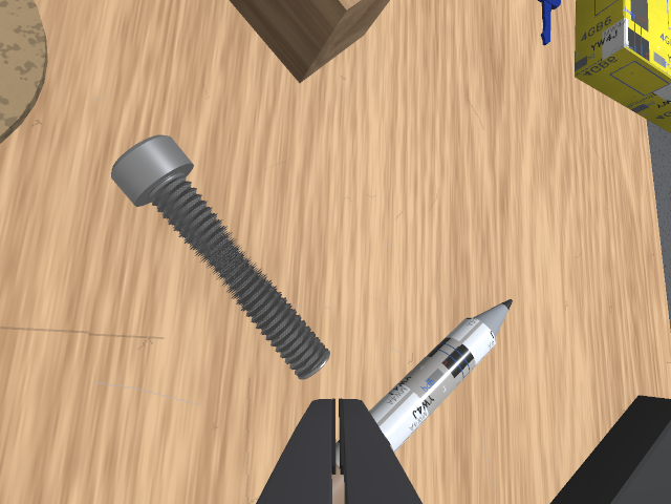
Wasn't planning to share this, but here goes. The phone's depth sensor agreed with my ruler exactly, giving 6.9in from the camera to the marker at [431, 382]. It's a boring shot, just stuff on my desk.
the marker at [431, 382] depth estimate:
6.9in.
